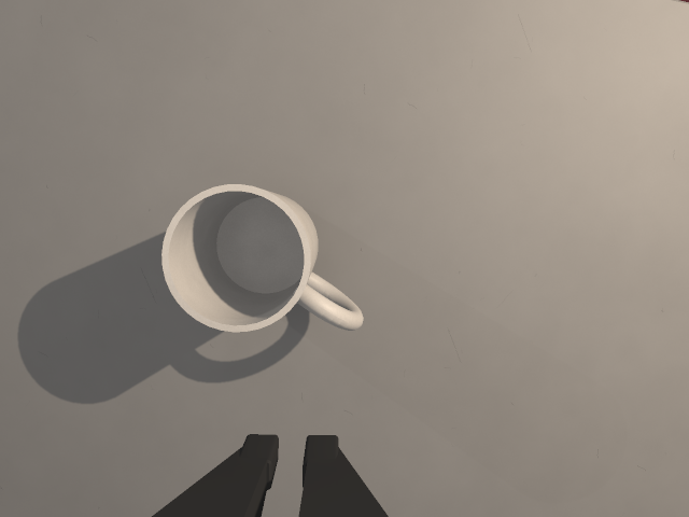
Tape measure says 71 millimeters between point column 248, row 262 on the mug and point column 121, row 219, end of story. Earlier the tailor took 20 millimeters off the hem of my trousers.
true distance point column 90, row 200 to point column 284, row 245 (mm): 105
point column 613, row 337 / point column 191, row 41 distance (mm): 275
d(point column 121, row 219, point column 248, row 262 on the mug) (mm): 71
